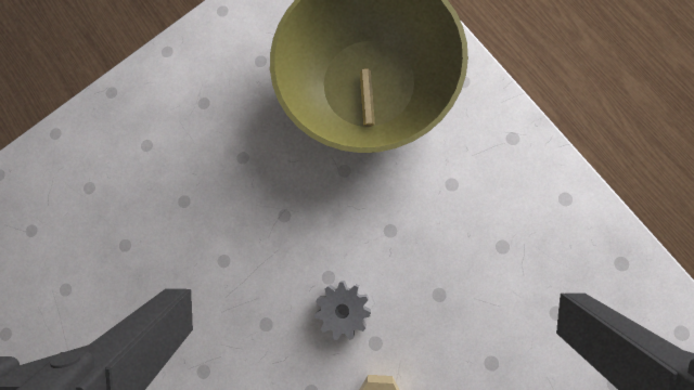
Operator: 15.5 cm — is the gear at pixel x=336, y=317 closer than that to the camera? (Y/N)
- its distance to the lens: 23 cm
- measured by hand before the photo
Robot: N
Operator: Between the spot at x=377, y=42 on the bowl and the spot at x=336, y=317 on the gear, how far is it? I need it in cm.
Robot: 18.1
